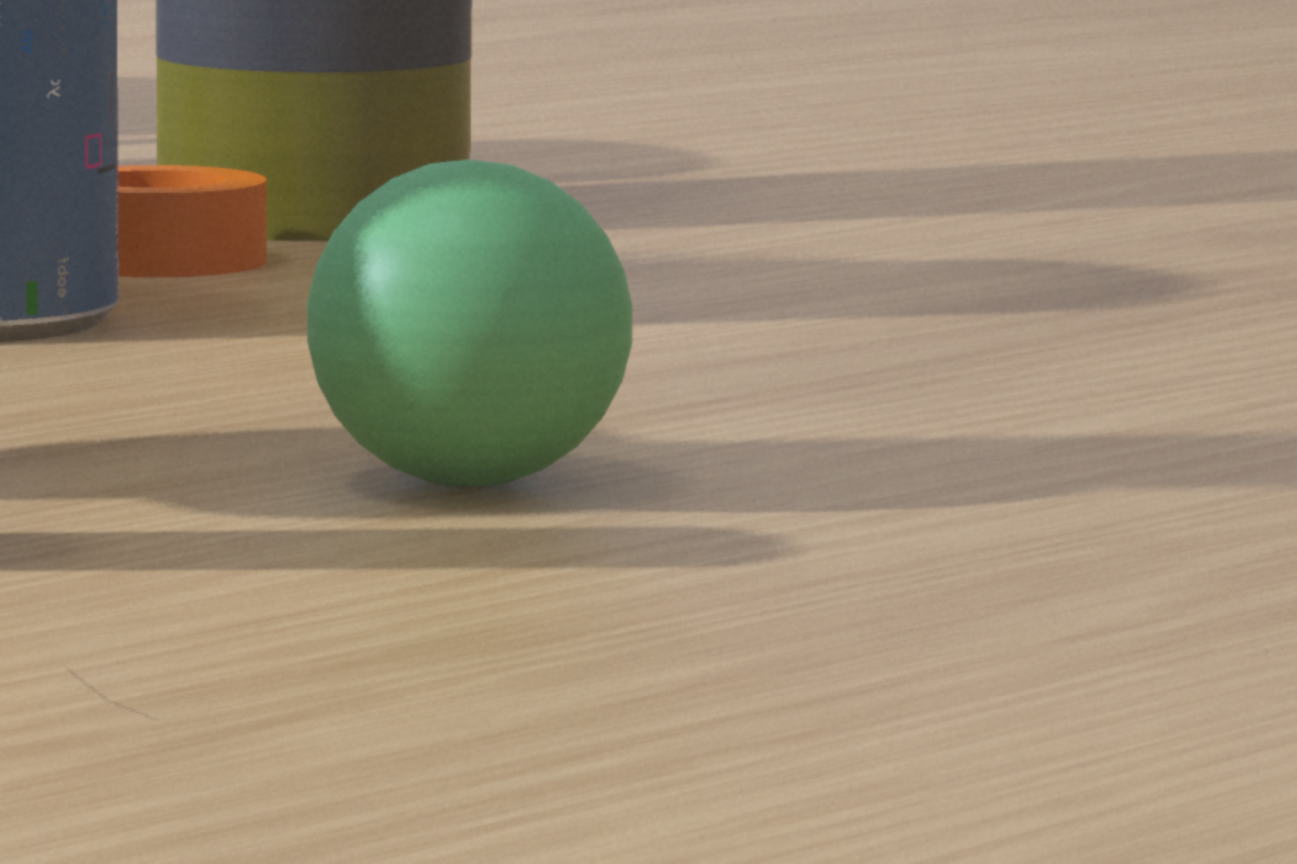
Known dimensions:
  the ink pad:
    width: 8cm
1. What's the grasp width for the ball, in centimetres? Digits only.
5.5
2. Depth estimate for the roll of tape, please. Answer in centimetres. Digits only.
109.5
